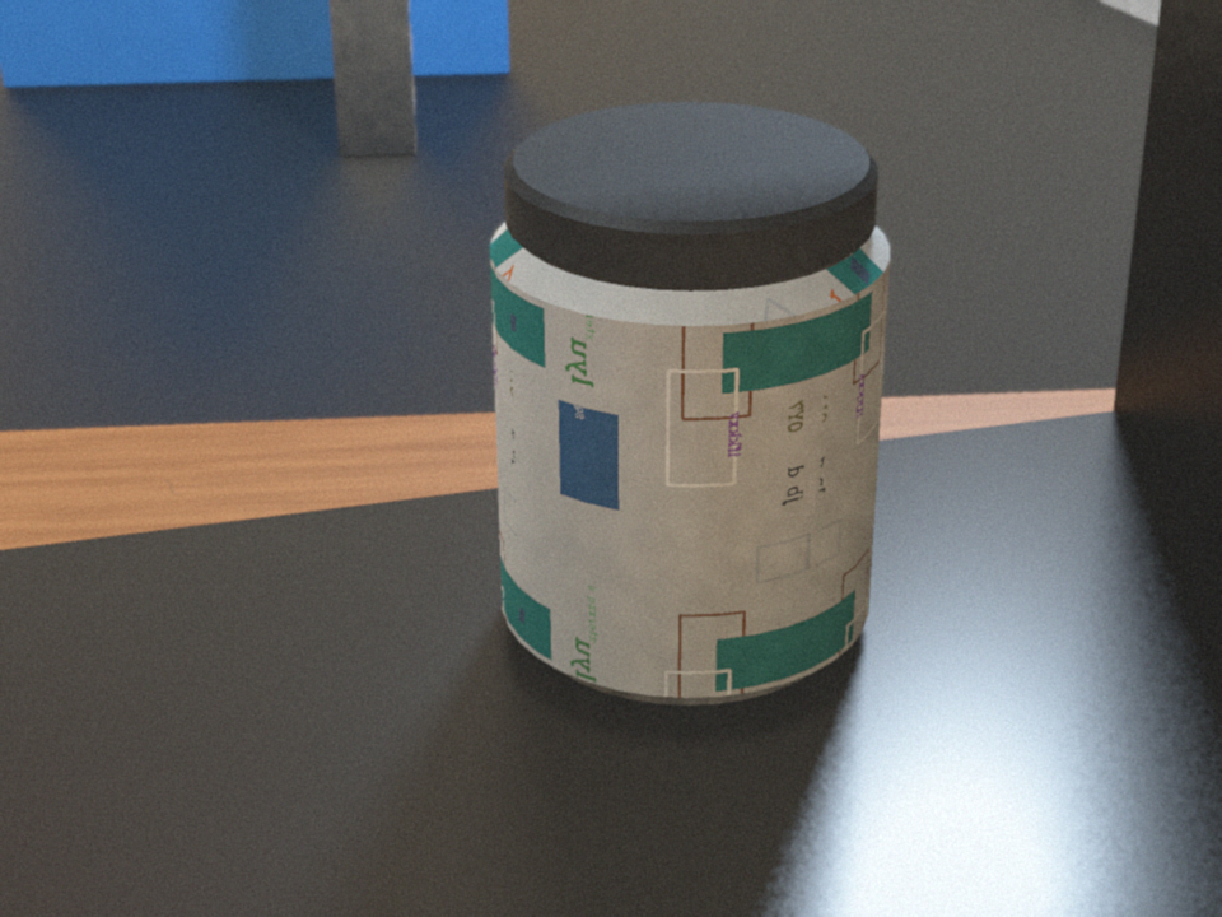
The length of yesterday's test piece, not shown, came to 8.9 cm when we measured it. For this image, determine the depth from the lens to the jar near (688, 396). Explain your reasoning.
Actual span ≈ 8.3 cm
Edge pixels: (495, 403), (880, 403)
Span in pixels = 880 - 495 = 385 px
Focal length ≈ 2110 px
Depth = focal length * actual span / span in pixels = 2110 * 8.3 / 385 = 45.5 cm
